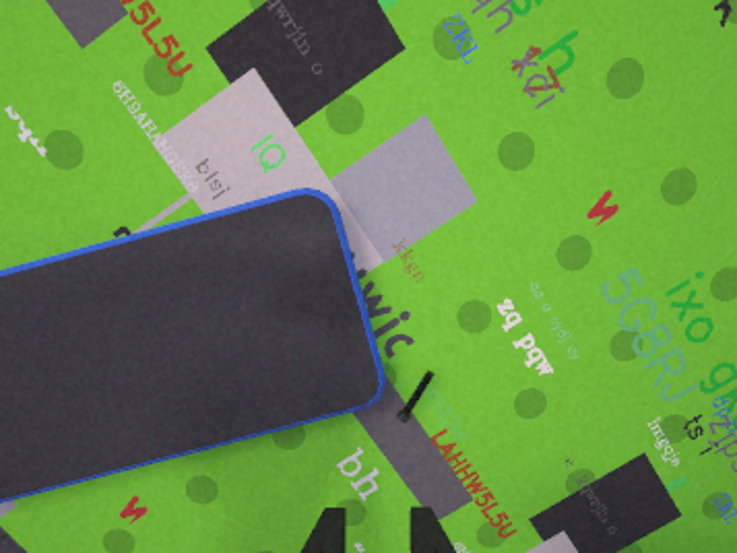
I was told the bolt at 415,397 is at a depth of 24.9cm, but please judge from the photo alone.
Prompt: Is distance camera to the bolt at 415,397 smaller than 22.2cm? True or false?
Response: True

